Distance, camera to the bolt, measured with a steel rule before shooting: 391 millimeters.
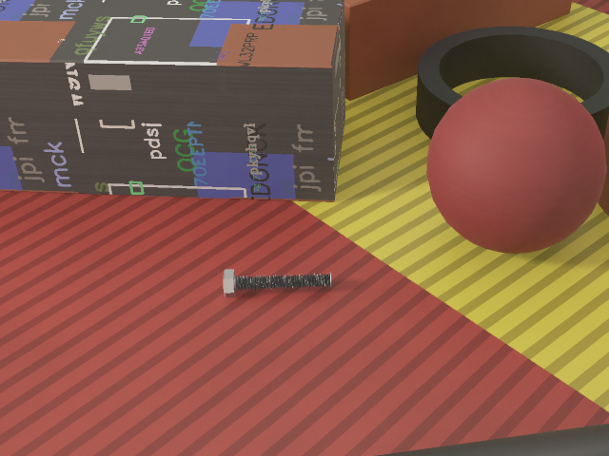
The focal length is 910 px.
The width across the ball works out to 73 millimeters.
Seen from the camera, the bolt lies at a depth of 391 millimeters.
